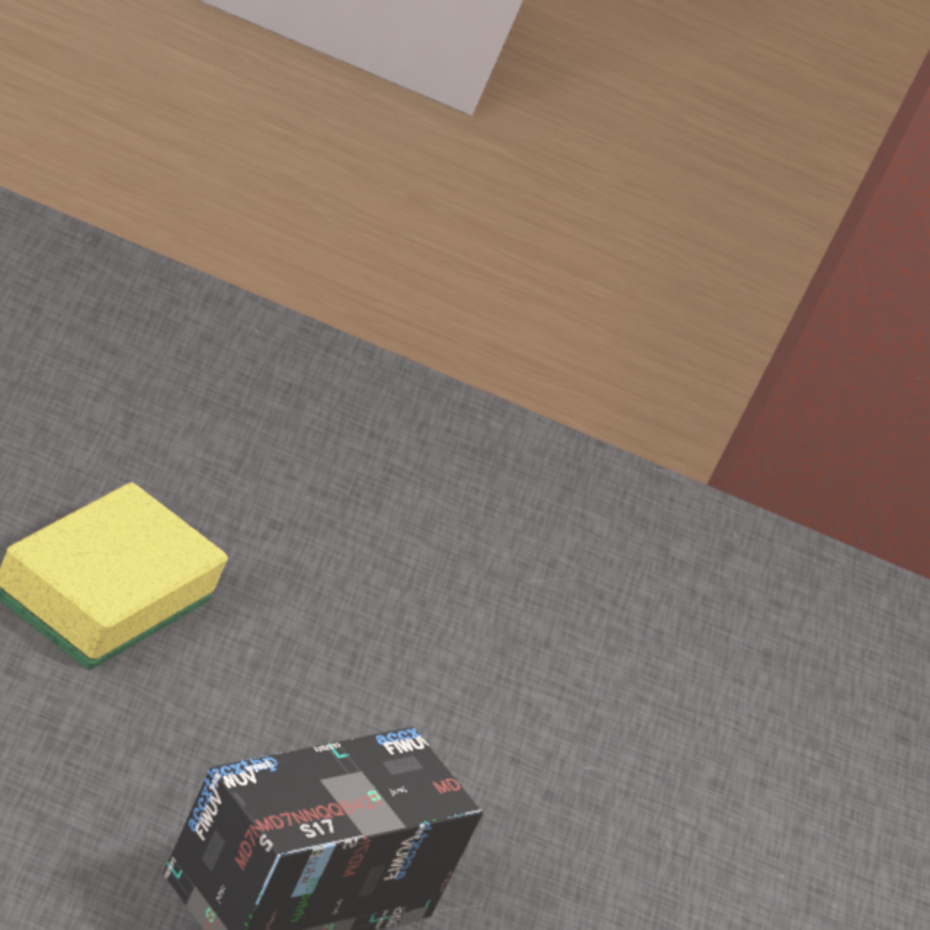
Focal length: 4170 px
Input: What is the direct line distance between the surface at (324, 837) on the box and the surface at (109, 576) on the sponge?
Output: Roughly 0.22 m.
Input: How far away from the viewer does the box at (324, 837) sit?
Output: The camera is 1.81 m from the box at (324, 837).
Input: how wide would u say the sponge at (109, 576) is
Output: 0.07 m
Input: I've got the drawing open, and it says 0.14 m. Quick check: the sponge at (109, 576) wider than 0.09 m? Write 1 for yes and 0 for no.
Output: 1
